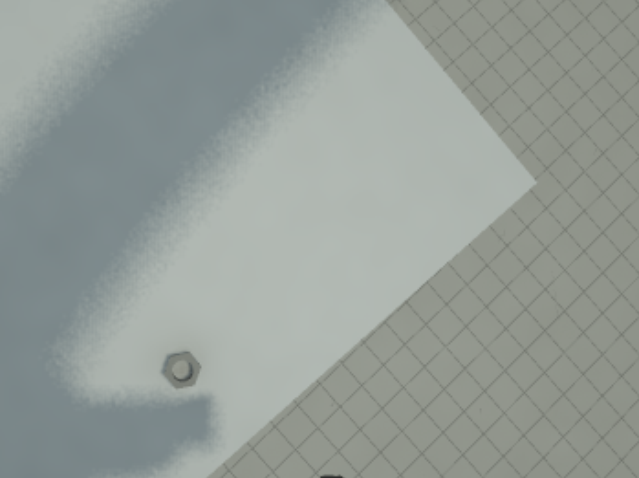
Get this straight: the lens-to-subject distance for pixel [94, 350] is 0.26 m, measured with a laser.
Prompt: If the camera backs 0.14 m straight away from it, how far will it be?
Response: 0.4 m

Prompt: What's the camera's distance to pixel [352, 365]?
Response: 0.286 m

